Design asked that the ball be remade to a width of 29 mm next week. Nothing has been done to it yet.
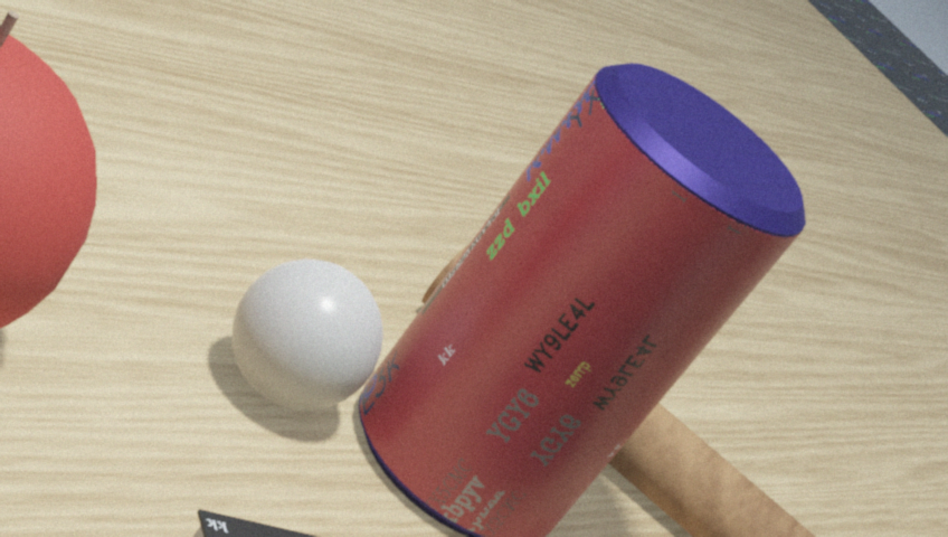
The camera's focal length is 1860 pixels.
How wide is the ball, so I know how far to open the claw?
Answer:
39 mm
